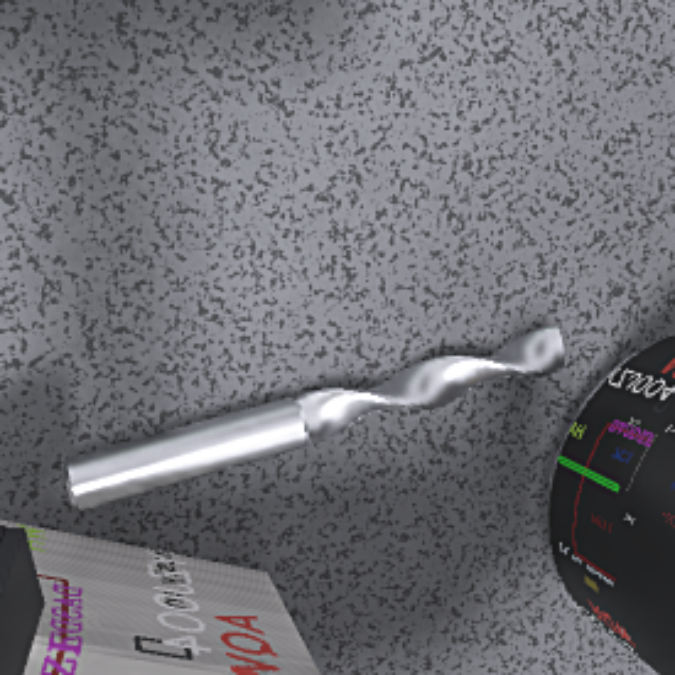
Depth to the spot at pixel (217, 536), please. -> The spot at pixel (217, 536) has a depth from the camera of 16.1 centimeters.
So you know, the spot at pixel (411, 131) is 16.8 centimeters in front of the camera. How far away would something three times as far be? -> It works out to 50.4 centimeters.
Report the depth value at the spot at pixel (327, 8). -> Measured from the camera, the spot at pixel (327, 8) is 16 centimeters away.
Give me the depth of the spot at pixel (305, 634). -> Along the camera's viewing axis, the spot at pixel (305, 634) is 17.7 centimeters out.
